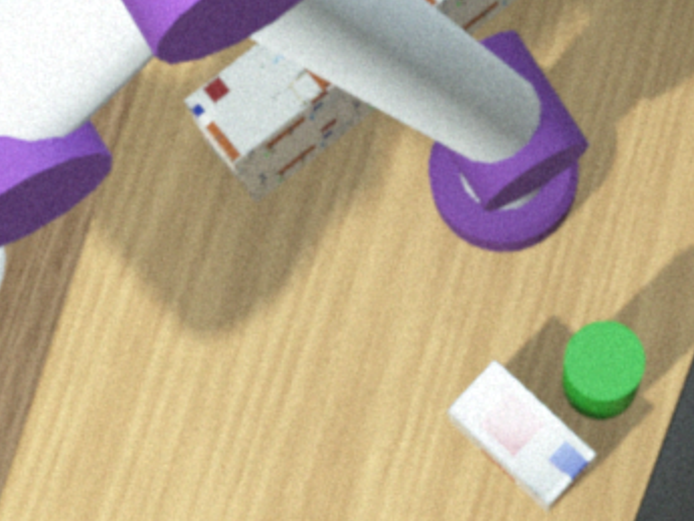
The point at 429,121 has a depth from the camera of 36.4 in.
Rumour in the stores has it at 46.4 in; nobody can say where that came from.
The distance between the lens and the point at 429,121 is 36.4 in.
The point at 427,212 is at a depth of 47.5 in.
